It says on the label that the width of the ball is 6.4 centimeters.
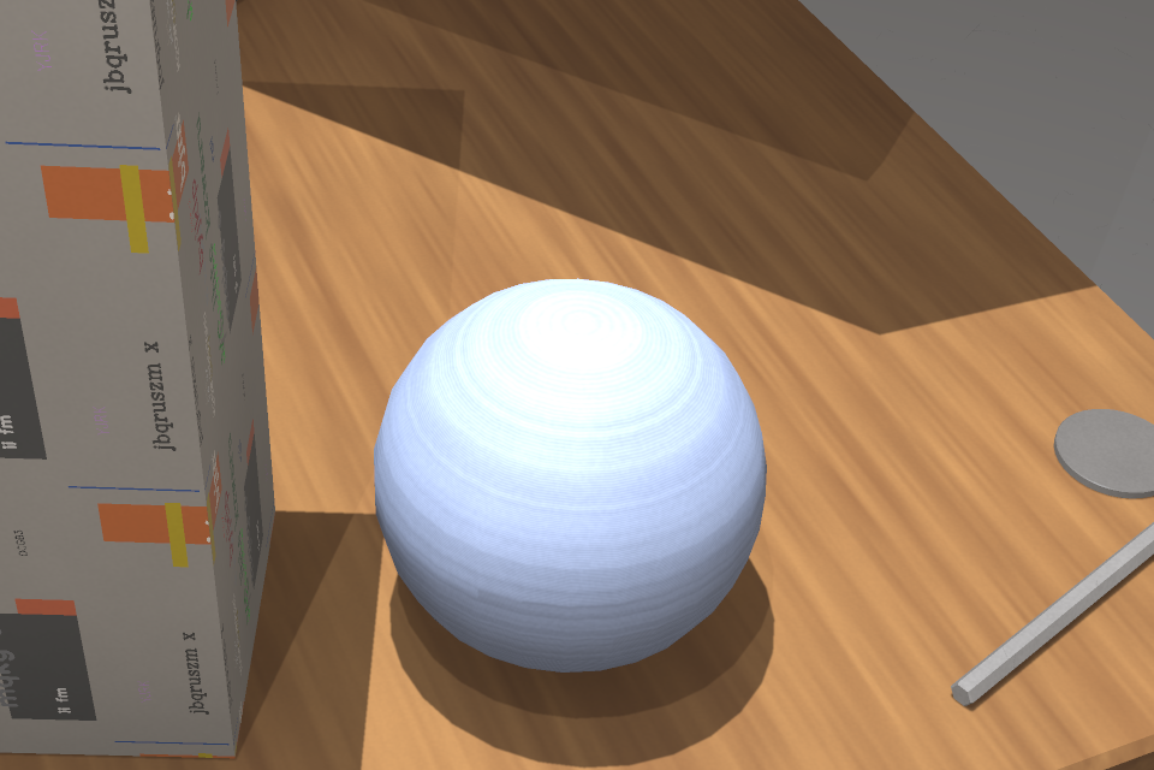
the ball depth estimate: 26.9 centimeters.
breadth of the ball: 6.4 centimeters.
